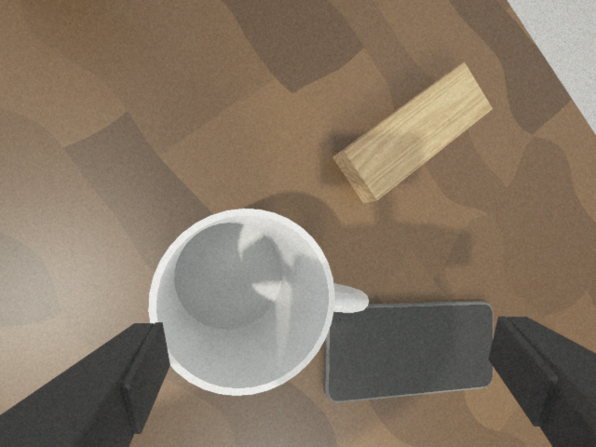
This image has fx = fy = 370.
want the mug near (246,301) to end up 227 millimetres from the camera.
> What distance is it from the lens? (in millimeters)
270
